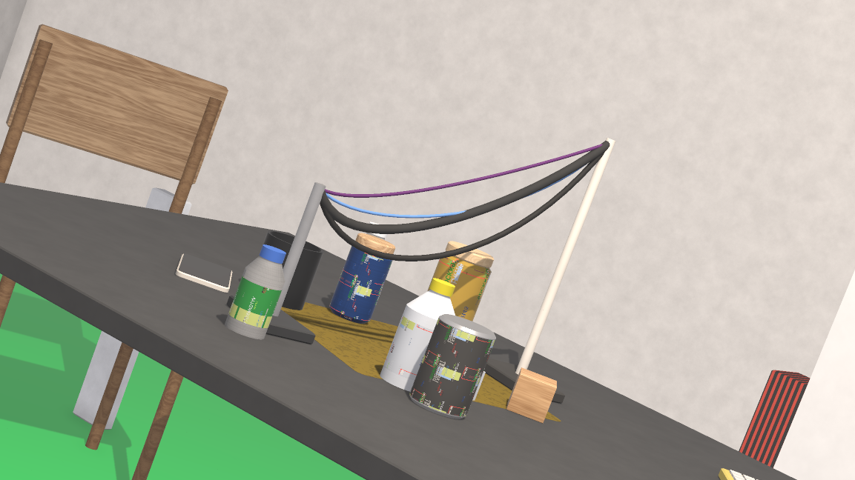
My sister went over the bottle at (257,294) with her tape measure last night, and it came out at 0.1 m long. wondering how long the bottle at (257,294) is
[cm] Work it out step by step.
Real size ~ 10.0 cm, as given
So the length is 10.0 cm.
